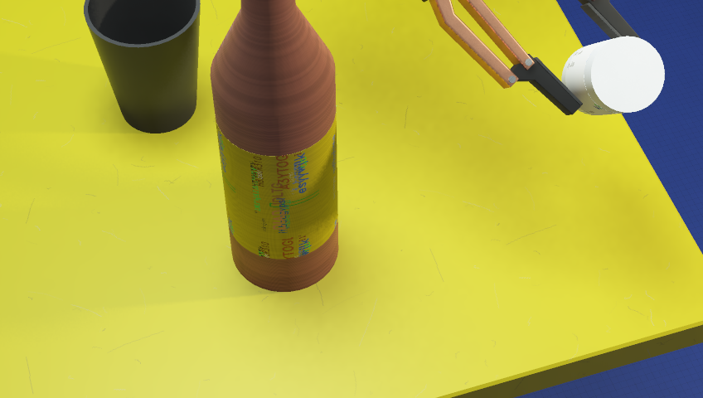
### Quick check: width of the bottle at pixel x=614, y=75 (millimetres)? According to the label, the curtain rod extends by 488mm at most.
About 45mm

